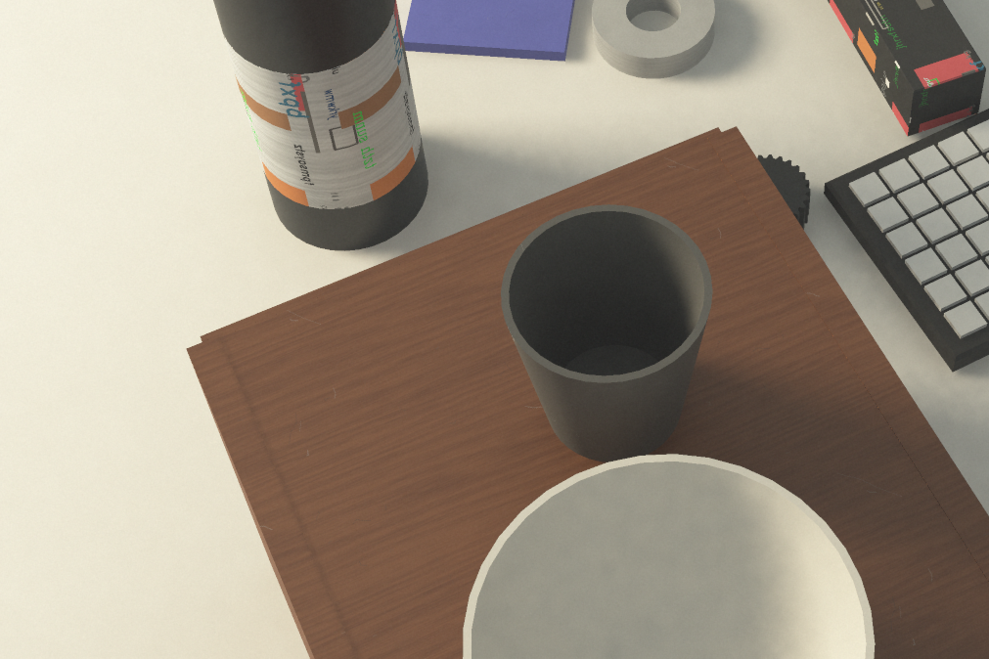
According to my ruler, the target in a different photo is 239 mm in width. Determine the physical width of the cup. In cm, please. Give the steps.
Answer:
Distance from the camera ≈ 76.9 cm
Endpoints: (501, 301), (696, 356)
Size in the image = √((696 − 501)² + (356 − 301)²) = 203 px
Focal length ≈ 2070 px
Real size = distance from the camera × size in the image ÷ focal length = 76.9 × 203 ÷ 2070 = 7.5 cm
